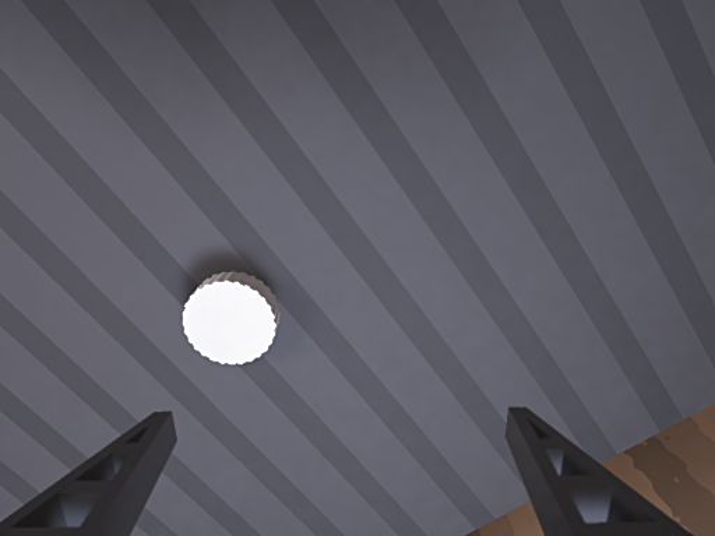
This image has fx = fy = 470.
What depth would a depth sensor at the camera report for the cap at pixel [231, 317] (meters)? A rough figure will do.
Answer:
about 0.22 m
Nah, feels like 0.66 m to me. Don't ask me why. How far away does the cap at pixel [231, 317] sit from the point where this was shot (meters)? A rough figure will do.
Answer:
about 0.22 m
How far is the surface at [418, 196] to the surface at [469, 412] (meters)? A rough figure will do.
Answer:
about 0.13 m
